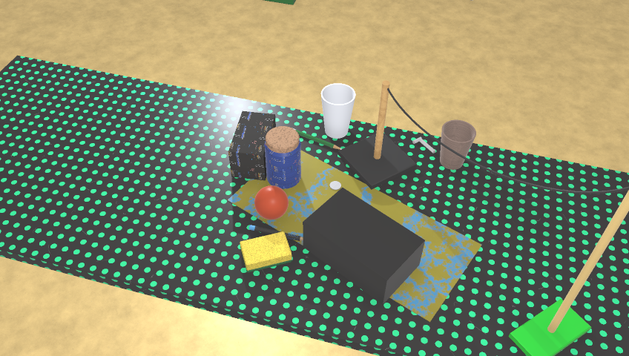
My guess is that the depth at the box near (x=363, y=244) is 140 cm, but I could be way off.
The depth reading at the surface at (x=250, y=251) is 109 cm.
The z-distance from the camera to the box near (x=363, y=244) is 104 cm.
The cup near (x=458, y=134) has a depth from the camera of 127 cm.
